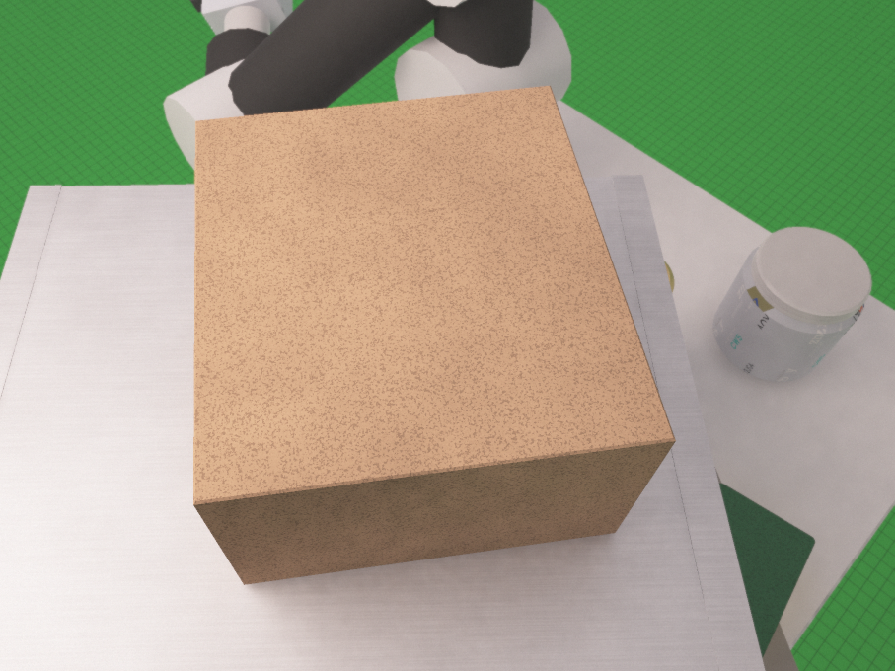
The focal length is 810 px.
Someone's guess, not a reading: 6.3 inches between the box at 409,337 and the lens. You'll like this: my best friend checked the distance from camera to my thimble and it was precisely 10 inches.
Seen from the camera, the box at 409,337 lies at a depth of 10.6 inches.
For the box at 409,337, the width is 5.8 inches.
